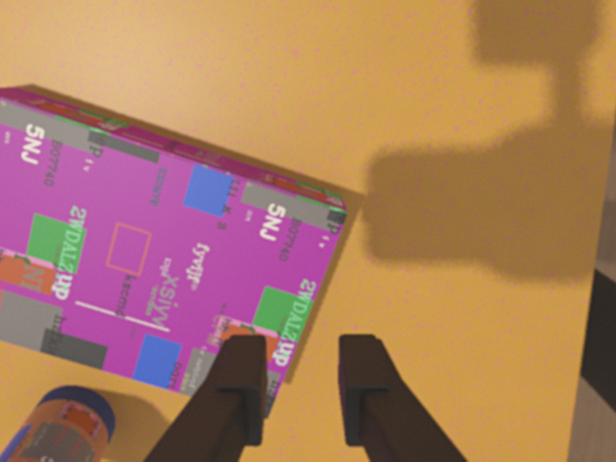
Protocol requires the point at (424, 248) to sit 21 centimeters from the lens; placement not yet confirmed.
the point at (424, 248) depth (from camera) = 29.5 centimeters.
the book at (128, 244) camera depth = 25.1 centimeters.
